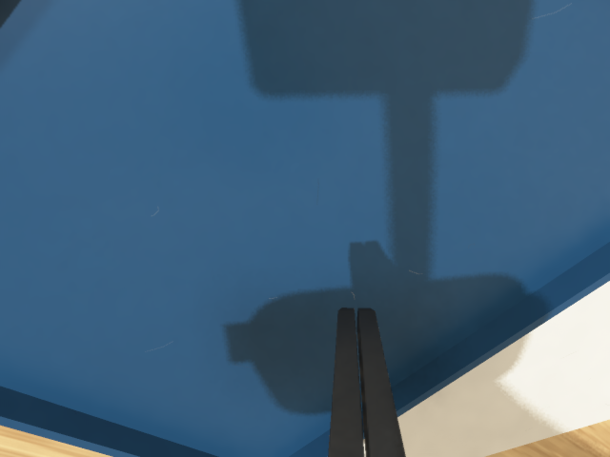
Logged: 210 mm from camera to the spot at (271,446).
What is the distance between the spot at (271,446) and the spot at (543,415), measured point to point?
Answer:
141 mm
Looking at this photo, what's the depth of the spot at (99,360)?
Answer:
158 mm
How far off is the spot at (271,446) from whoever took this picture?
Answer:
210 mm
